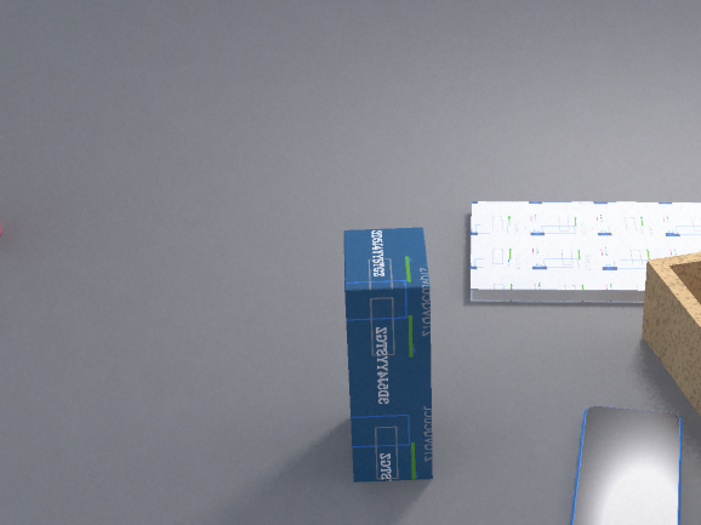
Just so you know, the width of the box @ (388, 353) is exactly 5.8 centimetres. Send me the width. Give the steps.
Actual span = 5.8 cm, as given
So the width is 5.8 cm.
